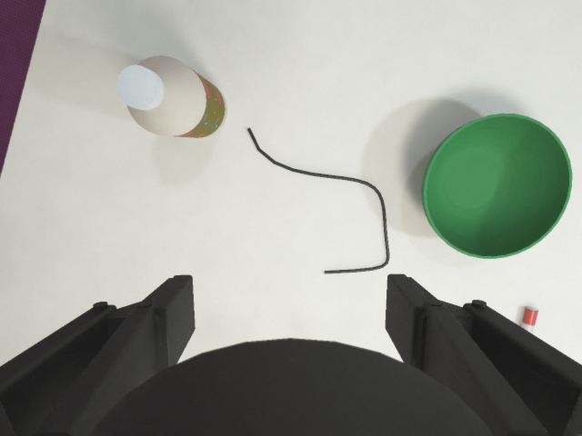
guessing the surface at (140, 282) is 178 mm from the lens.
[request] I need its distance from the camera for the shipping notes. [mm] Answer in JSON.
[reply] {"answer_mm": 476}
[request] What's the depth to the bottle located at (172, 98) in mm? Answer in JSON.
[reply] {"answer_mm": 289}
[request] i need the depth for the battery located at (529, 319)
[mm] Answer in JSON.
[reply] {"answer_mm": 464}
